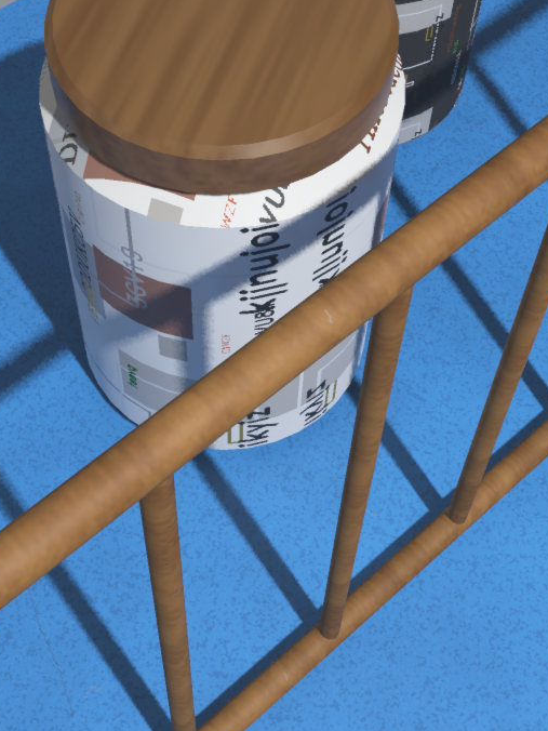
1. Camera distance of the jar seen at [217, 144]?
248 mm
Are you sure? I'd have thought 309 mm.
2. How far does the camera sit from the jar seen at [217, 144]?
248 mm
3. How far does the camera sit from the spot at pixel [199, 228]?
263 mm
